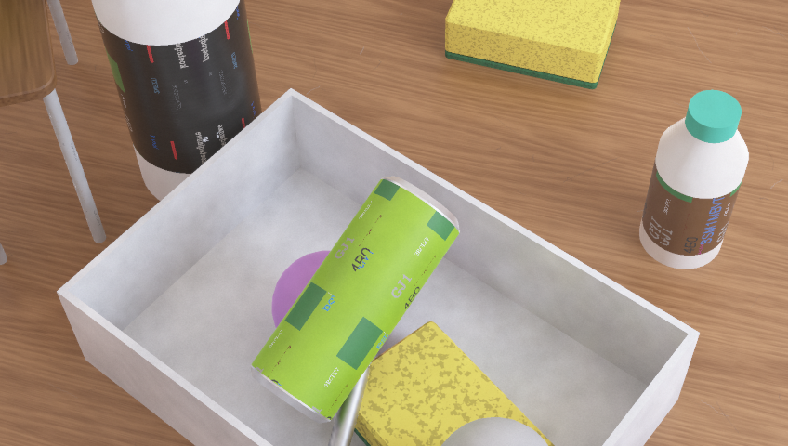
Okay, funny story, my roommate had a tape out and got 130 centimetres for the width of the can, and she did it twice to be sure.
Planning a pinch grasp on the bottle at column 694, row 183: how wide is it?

Around 5.2 centimetres

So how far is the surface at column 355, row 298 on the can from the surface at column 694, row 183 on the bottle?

Around 21.9 centimetres

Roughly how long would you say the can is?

Around 13.3 centimetres

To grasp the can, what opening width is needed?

Roughly 5.2 centimetres. The 130 centimetres figure must have the wrong number or unit.

